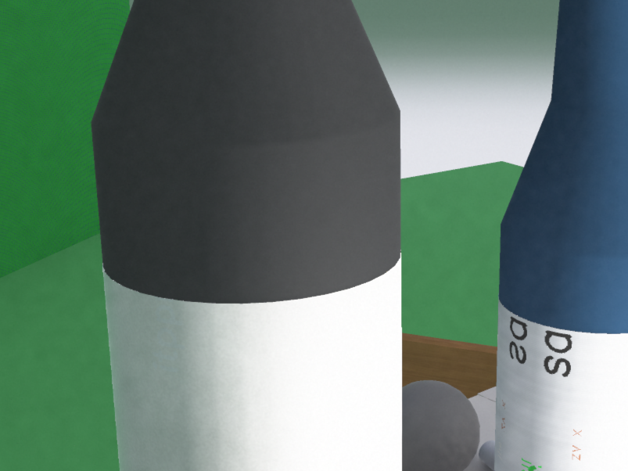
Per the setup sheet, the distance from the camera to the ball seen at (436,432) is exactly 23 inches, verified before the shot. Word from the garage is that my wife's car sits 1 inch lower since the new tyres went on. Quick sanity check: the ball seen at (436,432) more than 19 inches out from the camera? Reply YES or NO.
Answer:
YES.
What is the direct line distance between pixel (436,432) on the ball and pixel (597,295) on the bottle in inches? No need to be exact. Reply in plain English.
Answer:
Taking depth into account, pixel (436,432) on the ball and pixel (597,295) on the bottle are 7 inches apart.
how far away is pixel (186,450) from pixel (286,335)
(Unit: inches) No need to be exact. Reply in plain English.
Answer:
Measured in 3D, the distance from pixel (286,335) to pixel (186,450) is 2 inches.
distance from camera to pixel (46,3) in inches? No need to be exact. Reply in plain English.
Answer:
Pixel (46,3) is at a depth of 250 inches.
